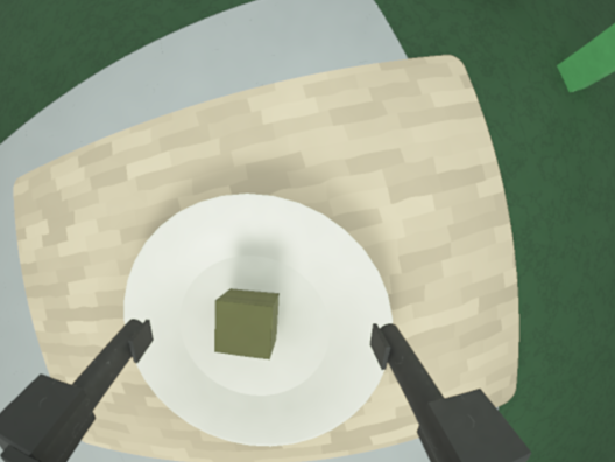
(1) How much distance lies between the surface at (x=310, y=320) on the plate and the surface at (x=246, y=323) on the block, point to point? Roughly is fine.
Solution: Approx. 7 cm
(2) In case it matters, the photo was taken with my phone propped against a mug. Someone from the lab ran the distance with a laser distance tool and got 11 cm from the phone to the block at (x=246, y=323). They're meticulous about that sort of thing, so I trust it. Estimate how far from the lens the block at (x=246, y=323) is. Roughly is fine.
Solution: 11 cm
